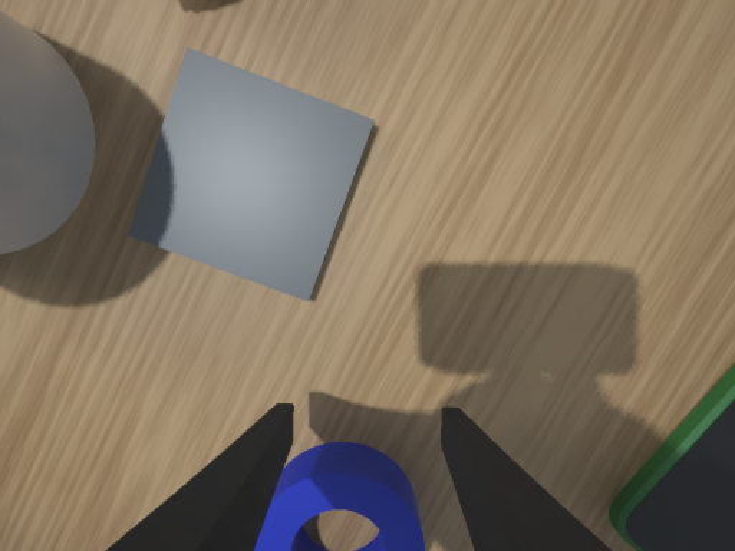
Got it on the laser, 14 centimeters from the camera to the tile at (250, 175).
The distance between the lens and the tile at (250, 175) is 14 centimeters.
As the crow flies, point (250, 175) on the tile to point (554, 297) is 12.9 centimeters.
